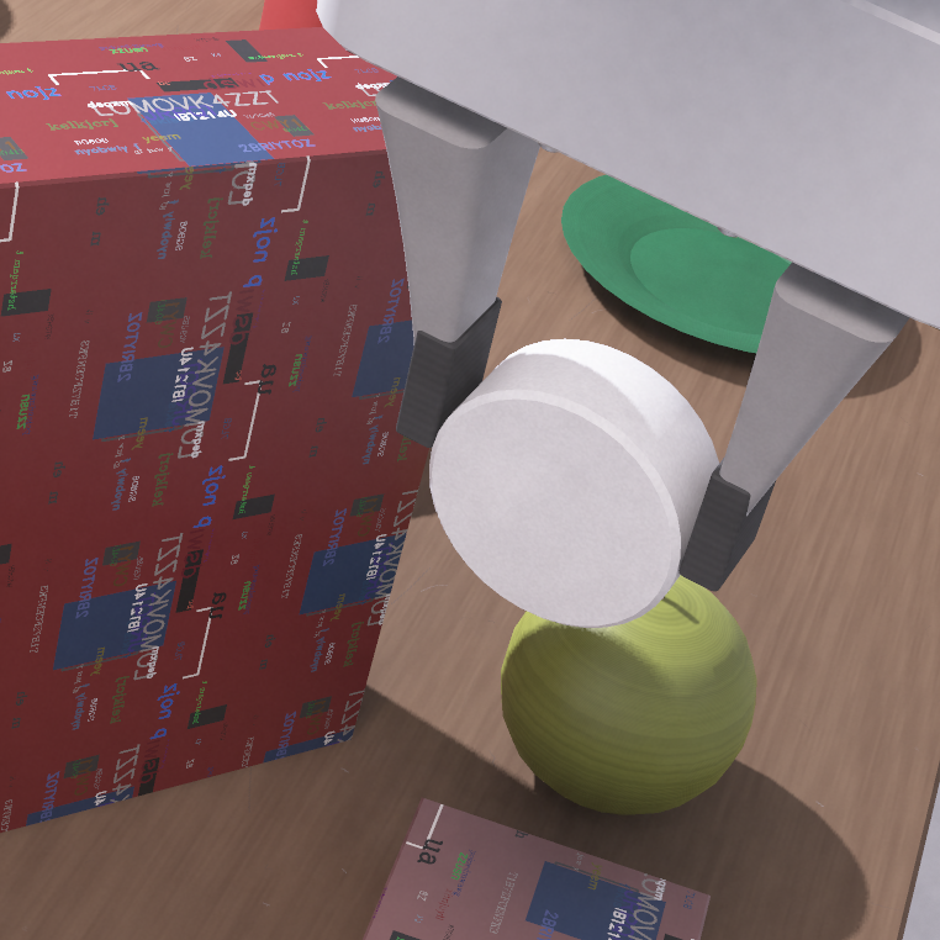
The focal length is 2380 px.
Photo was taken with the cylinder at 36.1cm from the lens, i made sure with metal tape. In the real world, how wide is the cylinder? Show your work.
Depth ~ 36.1 cm (as stated)
Edges: (478, 387), (676, 578)
Span in pixels = sqrt((676 - 478)**2 + (578 - 387)**2) = 275 px
Physical span = depth * span in pixels / focal length = 36.1 * 275 / 2380 = 4.2 cm
